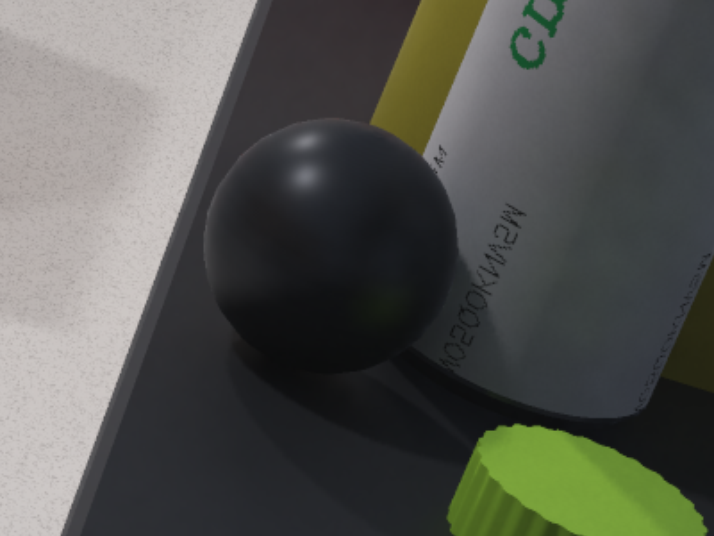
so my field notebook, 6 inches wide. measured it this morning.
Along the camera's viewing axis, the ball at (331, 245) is 36 inches out.
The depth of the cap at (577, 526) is 35 inches.
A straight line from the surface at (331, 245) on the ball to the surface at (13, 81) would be 82 inches long.
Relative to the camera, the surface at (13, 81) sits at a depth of 118 inches.
